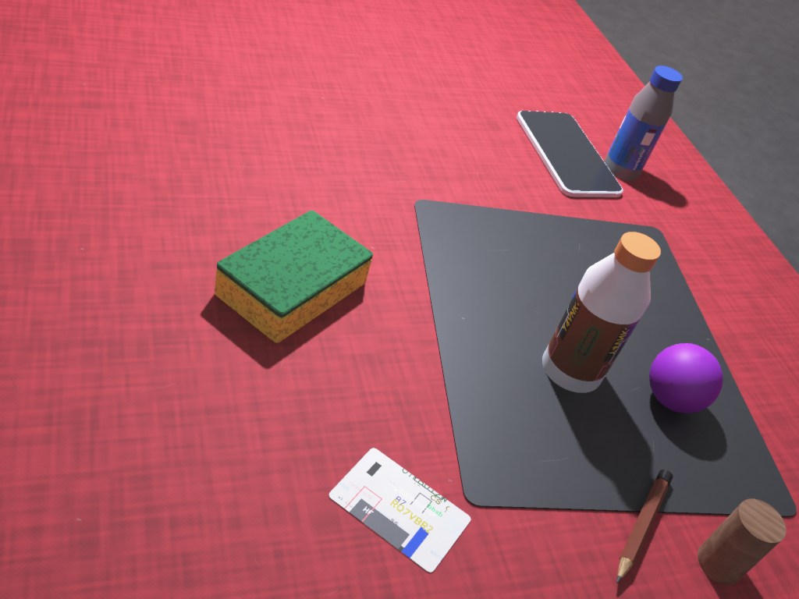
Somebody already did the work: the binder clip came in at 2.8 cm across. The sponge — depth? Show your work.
True size ≈ 7.9 cm
Opposite edges: (267, 234), (320, 313)
Size in the image = √((320 - 267)² + (313 - 234)²) = 95 px
Focal length ≈ 820 px
Distance from the camera = focal length × true size / size in the image = 820 × 7.9 / 95 = 68.2 cm
